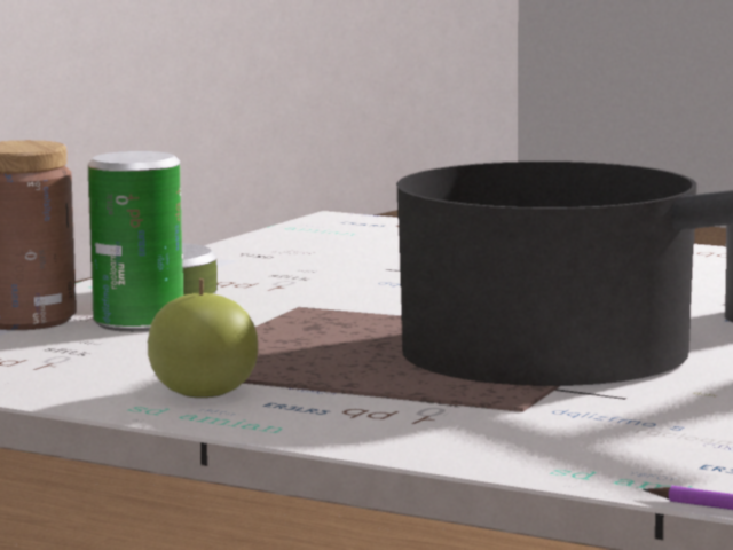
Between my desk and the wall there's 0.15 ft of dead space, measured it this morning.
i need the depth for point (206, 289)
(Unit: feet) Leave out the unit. 5.5
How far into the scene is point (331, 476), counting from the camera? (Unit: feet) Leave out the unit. 4.1
